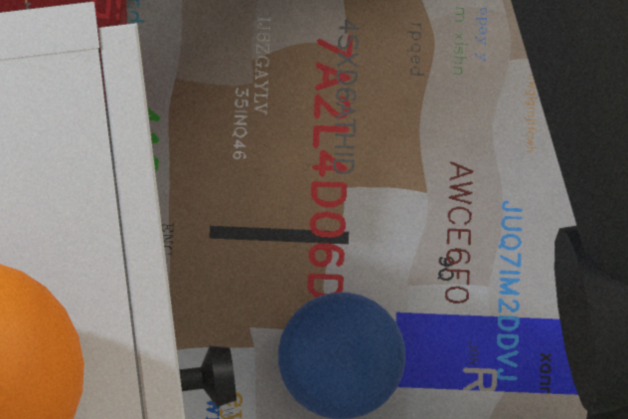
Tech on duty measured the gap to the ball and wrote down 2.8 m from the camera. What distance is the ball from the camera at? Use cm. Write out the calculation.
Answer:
Distance from the camera ≈ 280.0 cm (from the question)
There's nothing to calculate: the depth is 280.0 cm.
